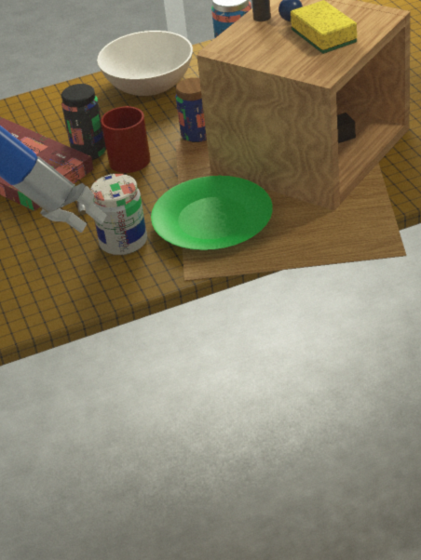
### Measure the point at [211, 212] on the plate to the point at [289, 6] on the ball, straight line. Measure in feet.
Approximately 1.1 feet

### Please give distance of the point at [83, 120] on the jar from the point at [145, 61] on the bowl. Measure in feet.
Approximately 1.1 feet

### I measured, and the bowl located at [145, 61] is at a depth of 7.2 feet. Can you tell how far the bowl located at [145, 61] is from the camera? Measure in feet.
7.2 feet

